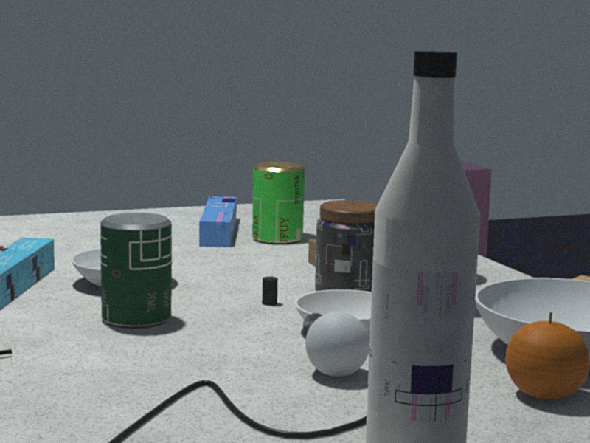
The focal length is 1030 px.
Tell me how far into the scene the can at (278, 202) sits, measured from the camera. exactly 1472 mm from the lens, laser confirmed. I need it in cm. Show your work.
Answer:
Depth: about 147.2 cm, as given
There's nothing to calculate: the depth is 147.2 cm.
